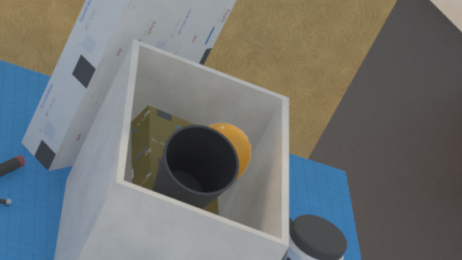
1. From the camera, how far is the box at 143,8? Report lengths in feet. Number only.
7.9
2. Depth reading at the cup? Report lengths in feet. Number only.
7.6
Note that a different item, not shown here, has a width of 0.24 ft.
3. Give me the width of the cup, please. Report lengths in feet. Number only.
0.3
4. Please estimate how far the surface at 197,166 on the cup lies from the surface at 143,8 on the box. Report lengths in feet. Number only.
0.7
